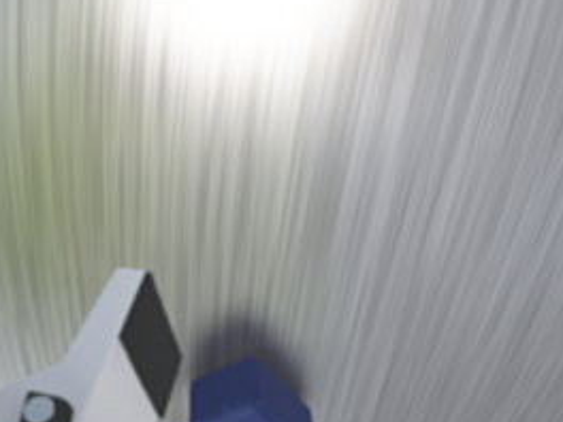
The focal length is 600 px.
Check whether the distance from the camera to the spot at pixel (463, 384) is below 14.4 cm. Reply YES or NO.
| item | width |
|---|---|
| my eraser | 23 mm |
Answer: NO
